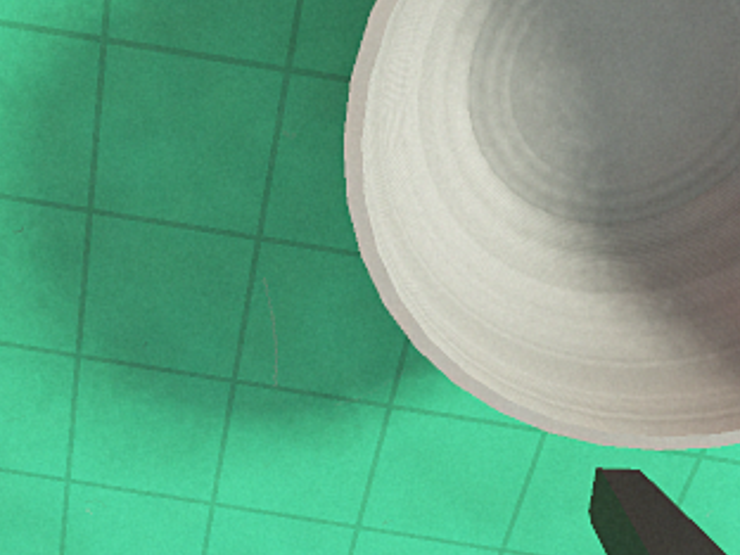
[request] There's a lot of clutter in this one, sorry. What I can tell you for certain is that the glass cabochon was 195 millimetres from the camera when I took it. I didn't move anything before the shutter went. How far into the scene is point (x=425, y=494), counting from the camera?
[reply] The camera is 236 millimetres from point (x=425, y=494).
